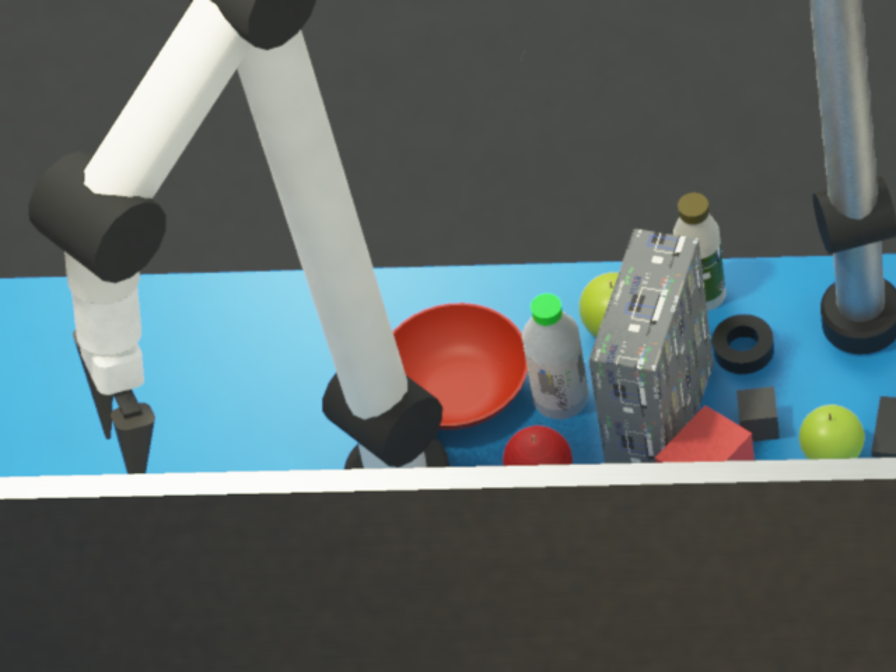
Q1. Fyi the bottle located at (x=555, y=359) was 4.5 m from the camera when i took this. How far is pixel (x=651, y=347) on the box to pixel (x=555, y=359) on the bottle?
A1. I get 0.19 m.

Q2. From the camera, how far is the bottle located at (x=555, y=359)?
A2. The answer is 4.5 m.

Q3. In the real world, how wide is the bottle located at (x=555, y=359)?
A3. 0.06 m

